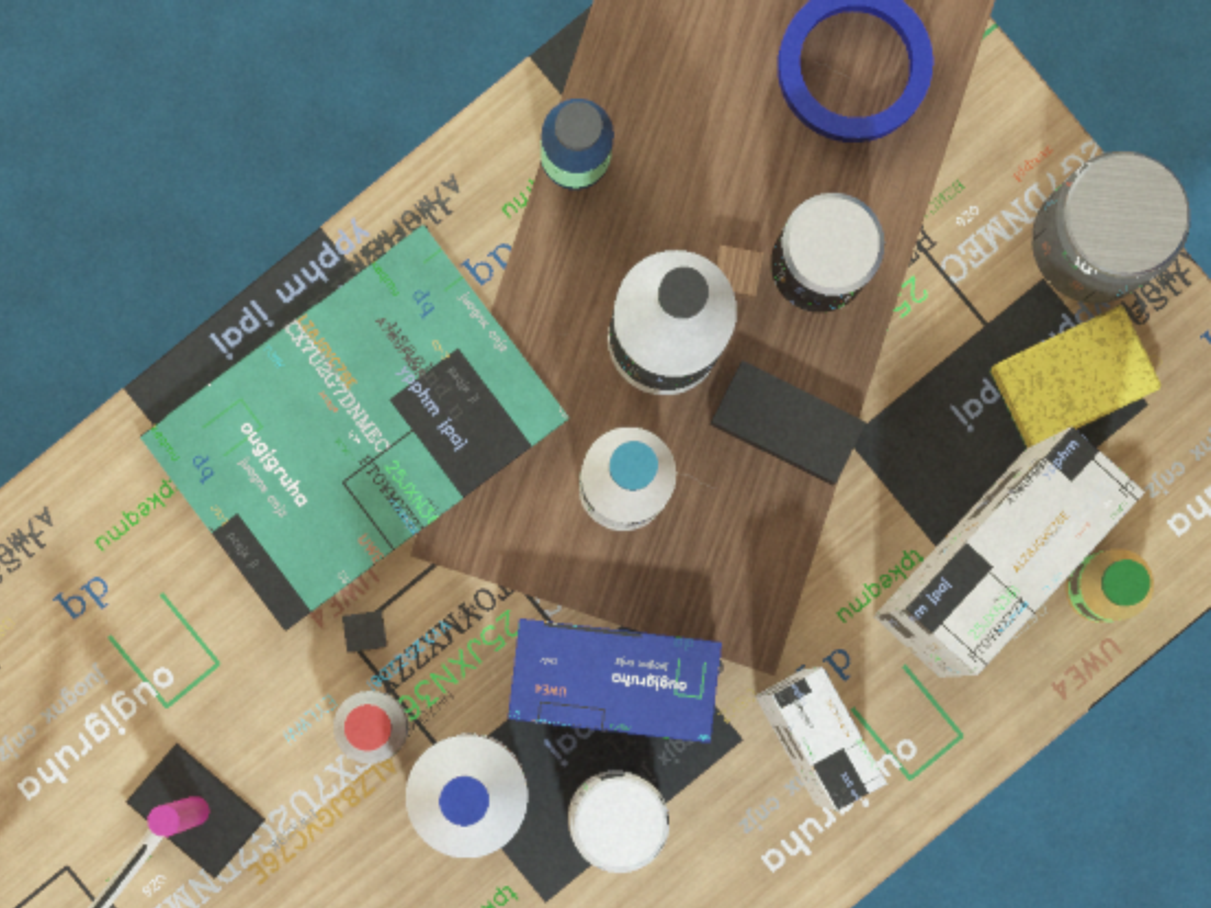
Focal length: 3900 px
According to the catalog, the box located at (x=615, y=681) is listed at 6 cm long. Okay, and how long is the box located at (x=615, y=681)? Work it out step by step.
Actual size = 6.0 cm (from the question)
So the length is 6.0 cm.
